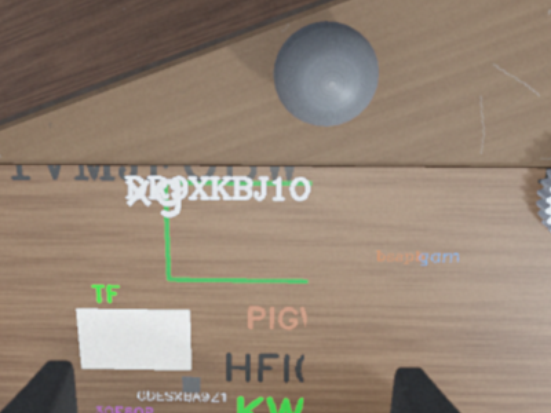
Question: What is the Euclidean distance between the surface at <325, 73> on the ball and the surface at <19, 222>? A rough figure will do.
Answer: 6 in.

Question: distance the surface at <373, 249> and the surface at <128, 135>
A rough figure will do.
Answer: 5 in.

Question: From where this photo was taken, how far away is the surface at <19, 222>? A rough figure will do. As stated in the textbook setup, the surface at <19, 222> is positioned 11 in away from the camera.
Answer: 11 in.

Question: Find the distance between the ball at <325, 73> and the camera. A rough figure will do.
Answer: 9 in.

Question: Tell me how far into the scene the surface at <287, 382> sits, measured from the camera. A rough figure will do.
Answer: 13 in.

